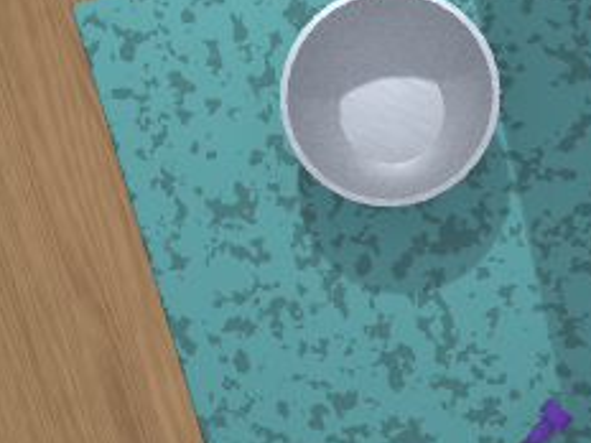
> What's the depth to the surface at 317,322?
332 millimetres
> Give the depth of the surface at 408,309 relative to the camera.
324 millimetres
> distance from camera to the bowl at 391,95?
329 millimetres
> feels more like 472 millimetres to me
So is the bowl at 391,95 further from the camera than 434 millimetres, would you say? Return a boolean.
False
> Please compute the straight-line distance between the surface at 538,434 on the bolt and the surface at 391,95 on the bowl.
172 millimetres
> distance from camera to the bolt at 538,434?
299 millimetres
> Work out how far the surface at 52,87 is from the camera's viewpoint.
1364 millimetres
